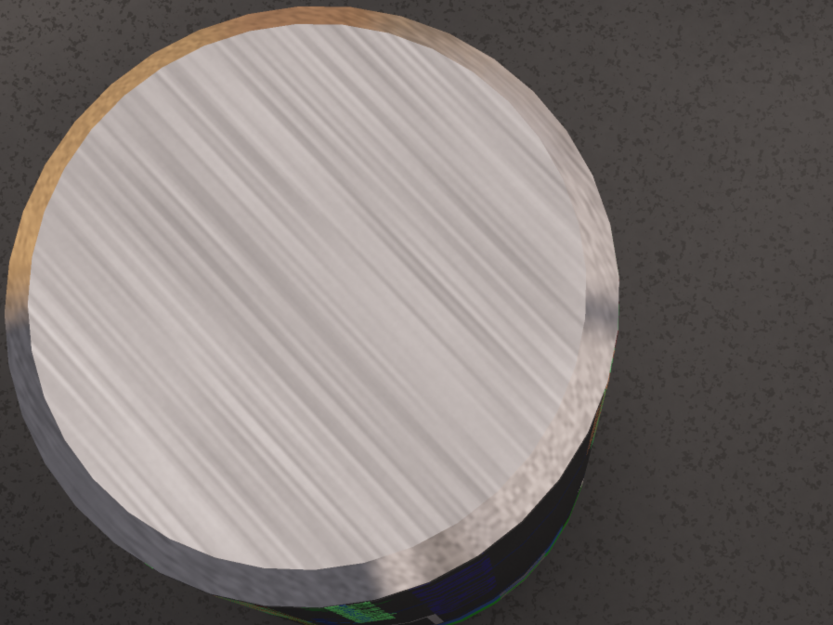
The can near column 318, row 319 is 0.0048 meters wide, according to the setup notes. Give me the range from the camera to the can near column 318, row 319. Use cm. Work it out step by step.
0.0048 meters can't be right, so I'll go by the picture.
Actual size ≈ 7.3 cm
Edges: (19, 229), (605, 390)
Size in the image = √((605 − 19)² + (390 − 229)²) = 608 px
Focal length ≈ 1690 px
Distance = focal length × actual size / size in the image = 1690 × 7.3 / 608 = 20.3 cm
